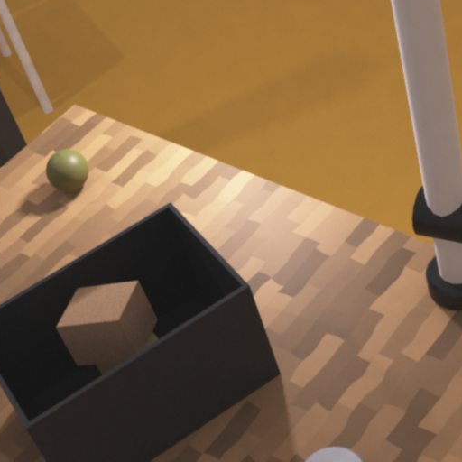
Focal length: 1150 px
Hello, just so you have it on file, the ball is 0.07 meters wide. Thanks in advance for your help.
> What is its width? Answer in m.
0.07 metres
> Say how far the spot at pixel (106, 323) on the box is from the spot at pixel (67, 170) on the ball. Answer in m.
It comes to 0.5 metres.
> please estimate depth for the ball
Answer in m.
The camera is 1.92 metres from the ball.
